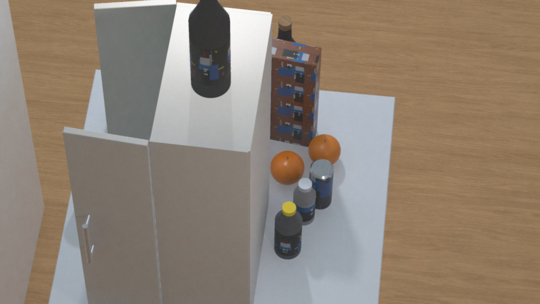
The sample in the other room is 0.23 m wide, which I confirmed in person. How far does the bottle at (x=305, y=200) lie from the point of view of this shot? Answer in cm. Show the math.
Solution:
Real size ≈ 4.8 cm
Edges: (293, 201), (315, 201)
Size in the image = 315 − 293 = 22 px
Focal length ≈ 1780 px
Distance from the camera = focal length × real size / size in the image = 1780 × 4.8 / 22 = 388.4 cm
